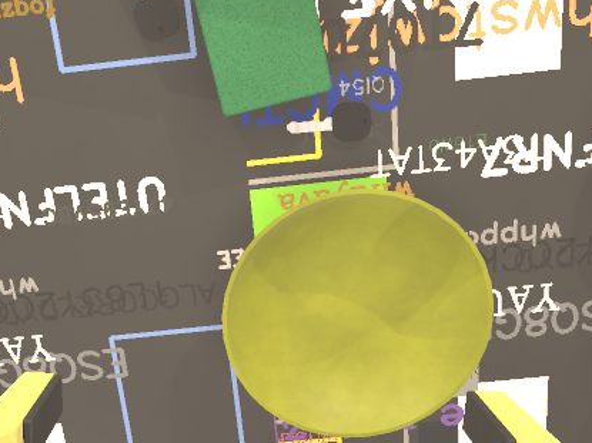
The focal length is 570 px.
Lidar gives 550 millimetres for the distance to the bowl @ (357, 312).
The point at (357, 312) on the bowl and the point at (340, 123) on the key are 178 millimetres apart.
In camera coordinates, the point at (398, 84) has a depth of 502 millimetres.
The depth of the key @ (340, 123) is 501 millimetres.
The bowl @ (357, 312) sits 550 millimetres from the camera.
